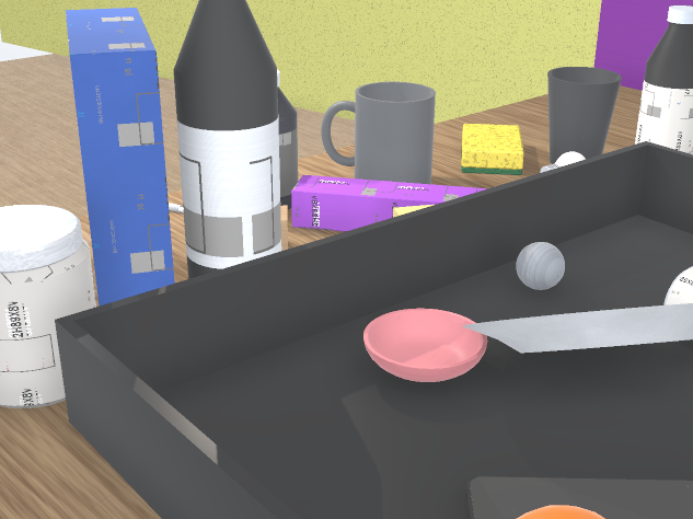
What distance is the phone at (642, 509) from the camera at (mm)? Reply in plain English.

It's 535 millimeters away.

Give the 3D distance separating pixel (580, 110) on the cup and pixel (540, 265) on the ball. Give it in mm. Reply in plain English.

~332 millimeters

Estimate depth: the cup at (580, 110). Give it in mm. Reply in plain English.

Approximately 1052 millimeters.

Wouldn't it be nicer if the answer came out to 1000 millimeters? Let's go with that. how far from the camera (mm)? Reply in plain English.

The cup at (580, 110) sits about 1052 millimeters away.

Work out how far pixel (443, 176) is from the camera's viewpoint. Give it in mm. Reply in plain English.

About 1066 millimeters from the camera.

